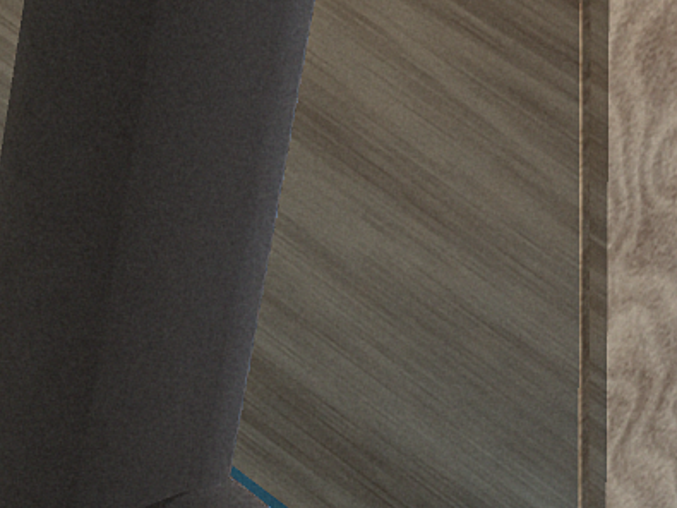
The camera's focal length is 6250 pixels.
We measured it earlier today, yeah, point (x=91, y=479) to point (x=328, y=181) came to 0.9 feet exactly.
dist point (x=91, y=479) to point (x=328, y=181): 0.9 feet
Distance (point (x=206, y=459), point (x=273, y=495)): 1.1 feet
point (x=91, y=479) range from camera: 4.3 feet
